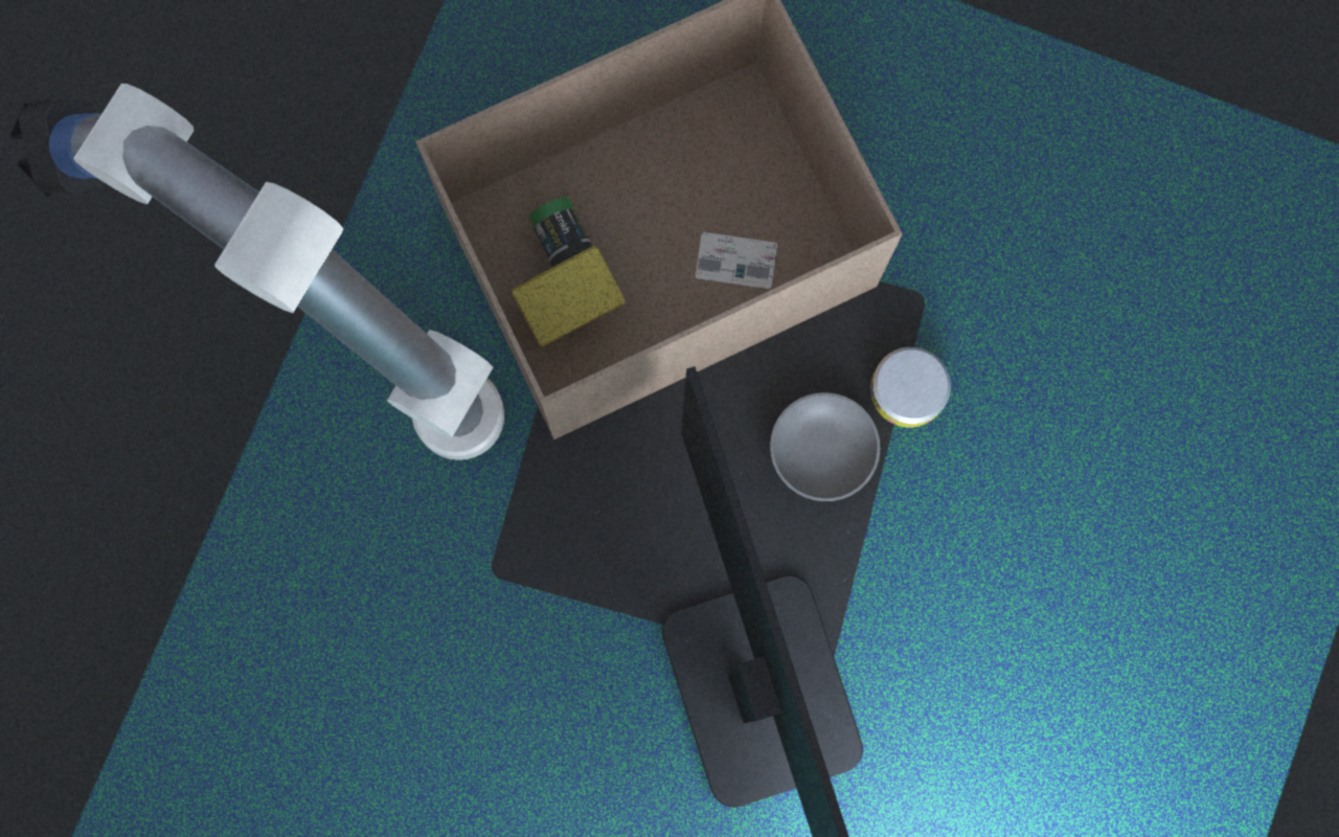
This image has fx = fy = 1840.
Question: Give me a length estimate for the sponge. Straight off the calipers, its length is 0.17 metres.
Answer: 0.17 metres

